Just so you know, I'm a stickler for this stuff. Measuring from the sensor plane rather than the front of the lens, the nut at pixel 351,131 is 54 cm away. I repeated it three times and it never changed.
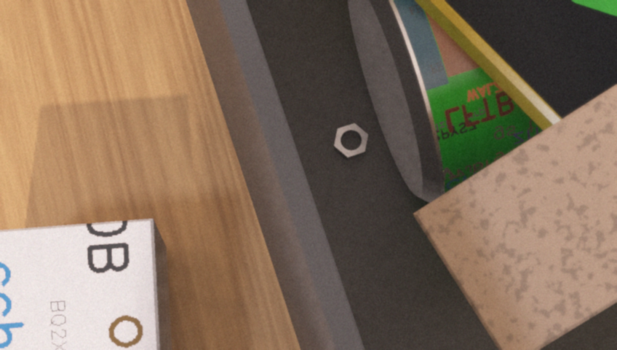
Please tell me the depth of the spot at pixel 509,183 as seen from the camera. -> 38.8 cm.
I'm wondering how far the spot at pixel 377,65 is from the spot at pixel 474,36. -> 5.7 cm.
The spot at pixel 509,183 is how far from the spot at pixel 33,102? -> 22.9 cm.
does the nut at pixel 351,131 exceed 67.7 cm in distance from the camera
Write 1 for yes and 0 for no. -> 0
